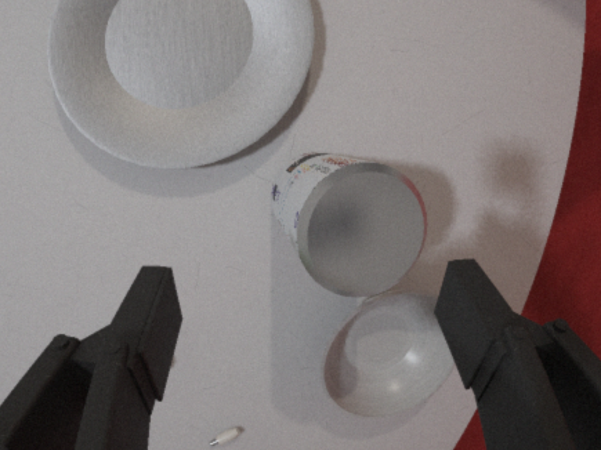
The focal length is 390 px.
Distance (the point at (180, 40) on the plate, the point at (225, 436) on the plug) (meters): 0.338
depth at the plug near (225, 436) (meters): 0.324
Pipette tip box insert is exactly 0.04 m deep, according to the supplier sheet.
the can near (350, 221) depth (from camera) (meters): 0.177
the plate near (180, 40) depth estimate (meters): 0.25
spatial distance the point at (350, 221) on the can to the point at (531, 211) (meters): 0.26
